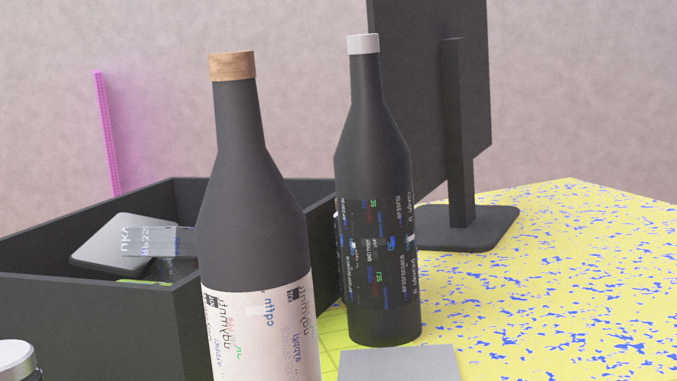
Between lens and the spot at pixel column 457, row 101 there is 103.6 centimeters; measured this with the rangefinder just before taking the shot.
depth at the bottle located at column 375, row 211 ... 69.8 centimeters
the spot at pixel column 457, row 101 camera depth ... 103.6 centimeters
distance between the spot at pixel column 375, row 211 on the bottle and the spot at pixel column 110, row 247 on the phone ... 30.4 centimeters
